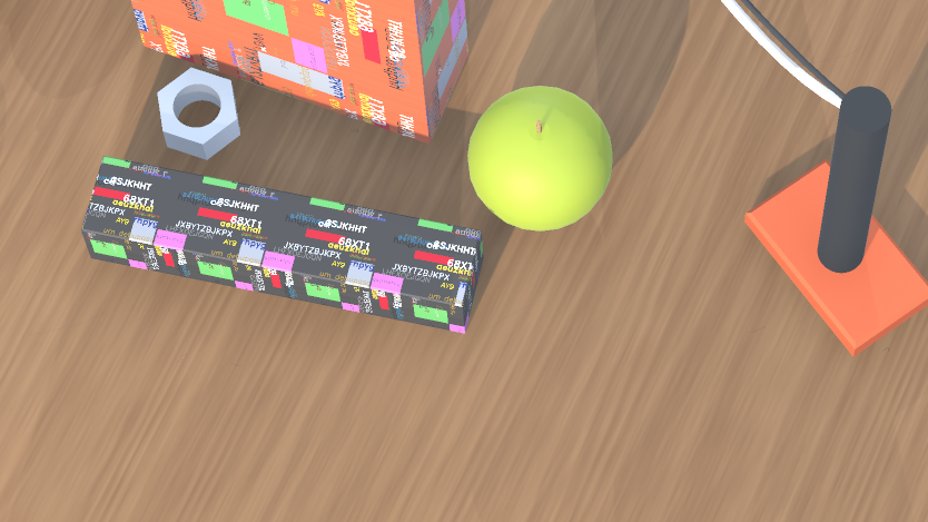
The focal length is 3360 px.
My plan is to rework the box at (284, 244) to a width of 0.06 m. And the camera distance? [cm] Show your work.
Actual size ≈ 5.4 cm
Opposite edges: (272, 294), (292, 193)
Apparent size = √((292 - 272)² + (294 - 193)²) = 103 px
Depth = focal length · actual size / apparent size = 3360 · 5.4 / 103 = 176.2 cm
